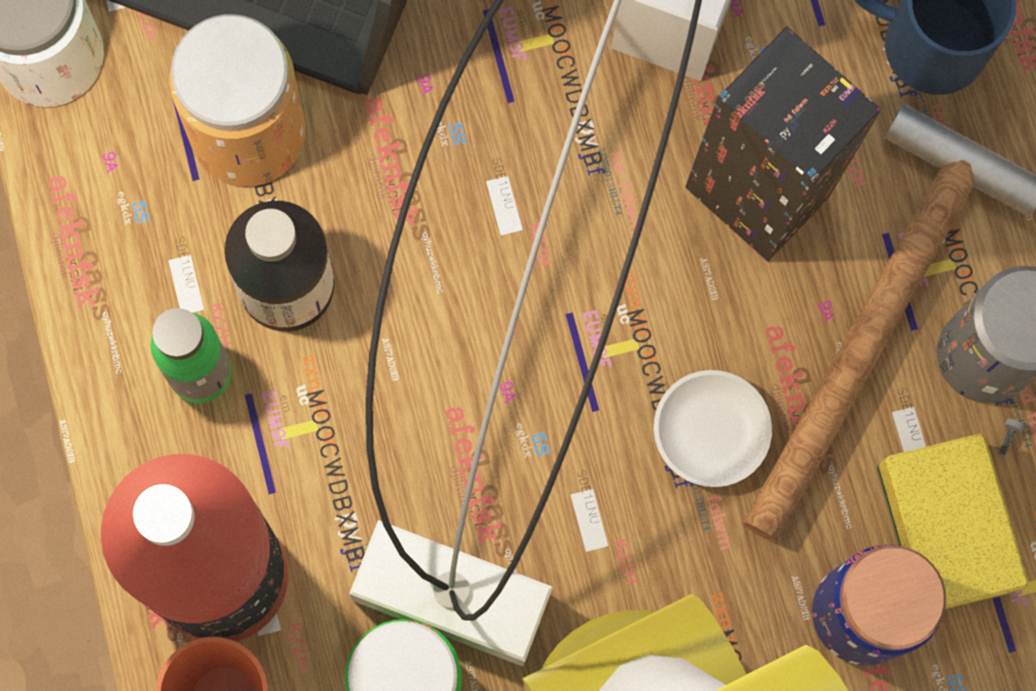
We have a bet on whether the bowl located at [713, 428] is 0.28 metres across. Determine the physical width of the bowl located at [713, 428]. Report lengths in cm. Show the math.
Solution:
Distance ≈ 152.3 cm
Endpoints: (671, 386), (754, 469)
Span in the image = √((754 - 671)² + (469 - 386)²) = 117 px
Focal length ≈ 2320 px
Physical span = distance × span in the image / focal length = 152.3 × 117 / 2320 = 7.7 cm
